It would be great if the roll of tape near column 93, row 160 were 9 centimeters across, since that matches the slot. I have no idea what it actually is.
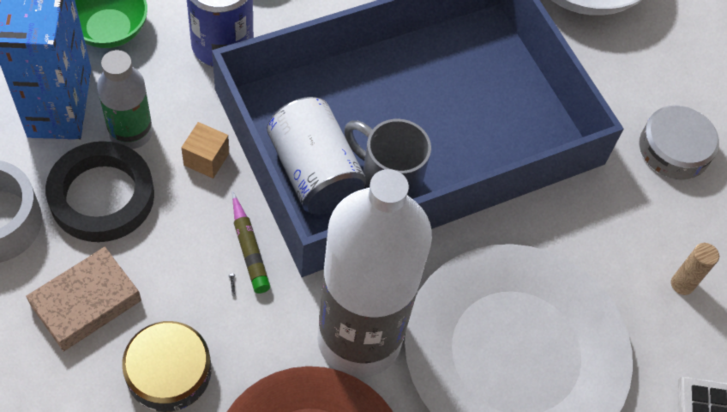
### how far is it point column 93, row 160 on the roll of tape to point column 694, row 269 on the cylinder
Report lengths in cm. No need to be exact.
roughly 65 centimeters

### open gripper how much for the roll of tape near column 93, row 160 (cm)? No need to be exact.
roughly 11 centimeters

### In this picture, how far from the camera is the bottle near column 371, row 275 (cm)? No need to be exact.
roughly 87 centimeters

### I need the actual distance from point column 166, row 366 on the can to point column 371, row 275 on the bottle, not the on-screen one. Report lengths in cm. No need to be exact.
roughly 27 centimeters

